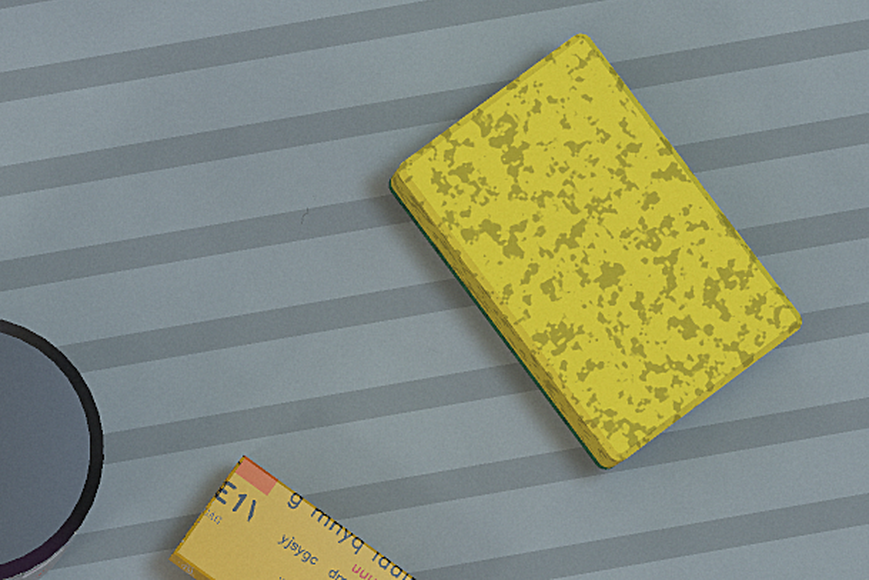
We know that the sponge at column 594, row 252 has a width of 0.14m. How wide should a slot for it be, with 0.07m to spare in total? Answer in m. 0.21
